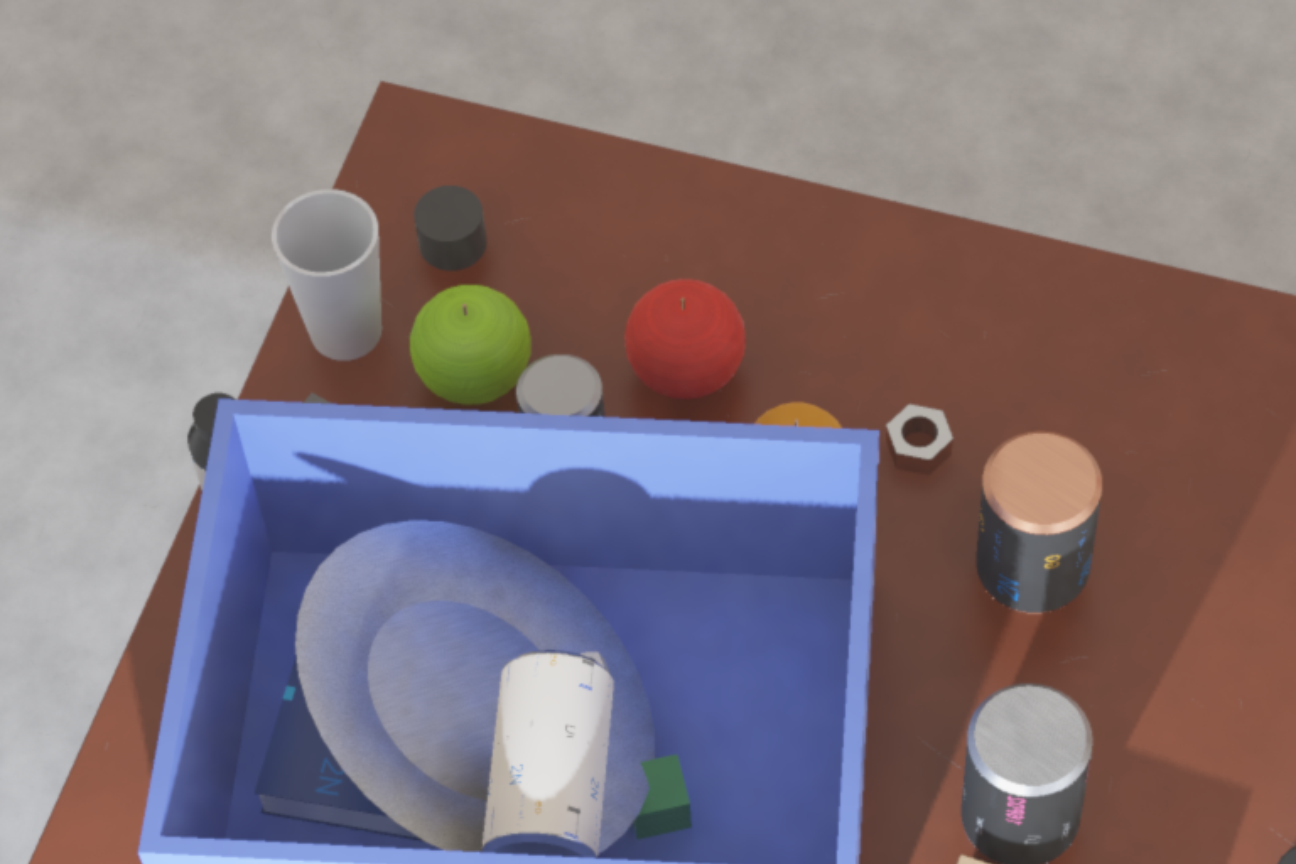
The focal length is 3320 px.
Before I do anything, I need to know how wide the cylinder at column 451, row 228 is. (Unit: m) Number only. 0.04
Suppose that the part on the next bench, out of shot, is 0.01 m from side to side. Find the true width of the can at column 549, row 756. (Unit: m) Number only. 0.06
